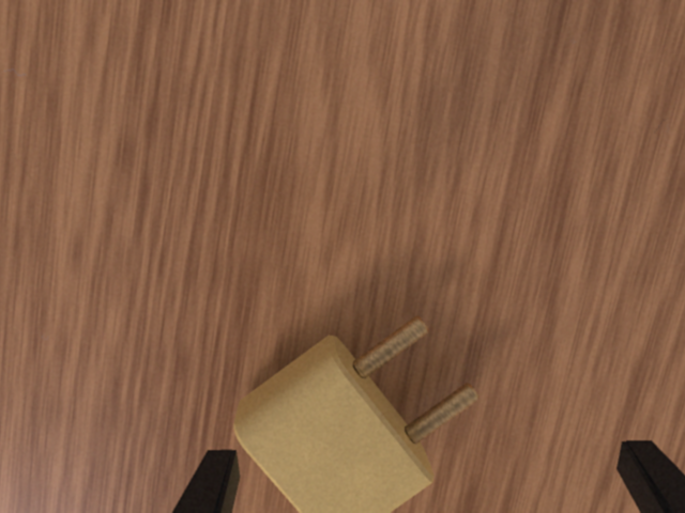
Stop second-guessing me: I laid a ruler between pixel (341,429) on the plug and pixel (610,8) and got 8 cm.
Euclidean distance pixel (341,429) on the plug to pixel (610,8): 8 cm
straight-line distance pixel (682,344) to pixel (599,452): 2.5 cm
